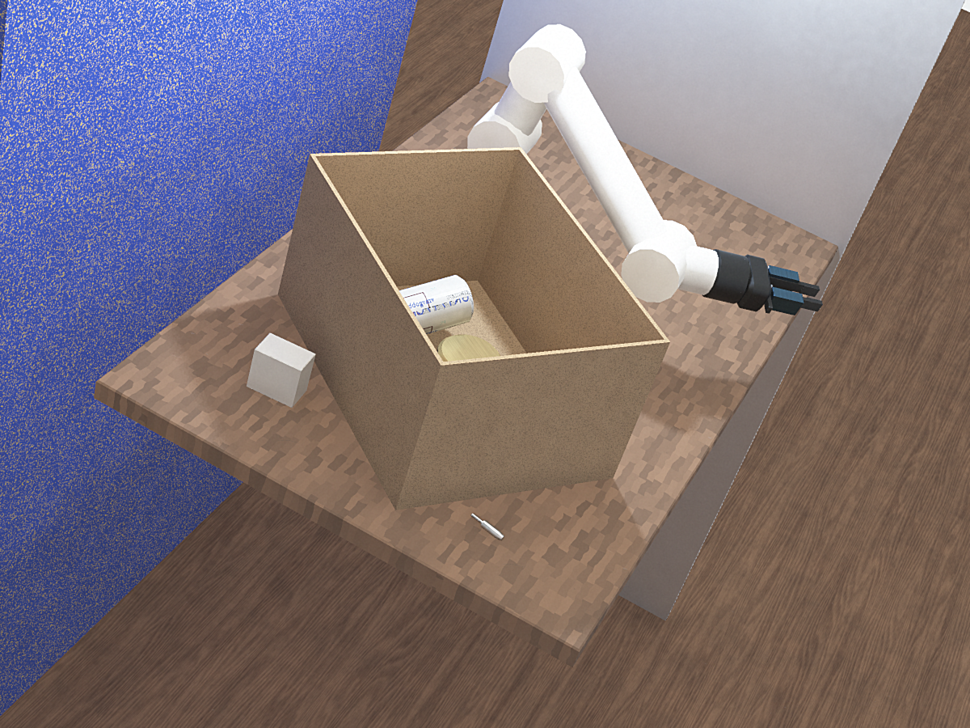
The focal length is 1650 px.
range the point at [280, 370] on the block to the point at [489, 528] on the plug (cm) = 31
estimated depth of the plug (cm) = 190
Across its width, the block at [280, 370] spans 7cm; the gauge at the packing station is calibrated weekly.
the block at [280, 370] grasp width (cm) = 7
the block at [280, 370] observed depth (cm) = 189
